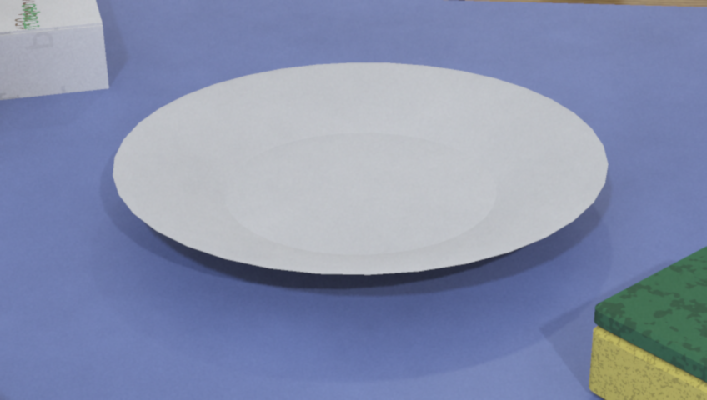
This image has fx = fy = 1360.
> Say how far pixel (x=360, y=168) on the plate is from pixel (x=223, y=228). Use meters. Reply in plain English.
roughly 0.069m
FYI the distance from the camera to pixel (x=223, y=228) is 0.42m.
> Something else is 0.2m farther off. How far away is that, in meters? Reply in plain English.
That comes to 0.62m.
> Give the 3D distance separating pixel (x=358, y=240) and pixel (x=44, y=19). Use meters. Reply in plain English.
Straight line: 0.191m.
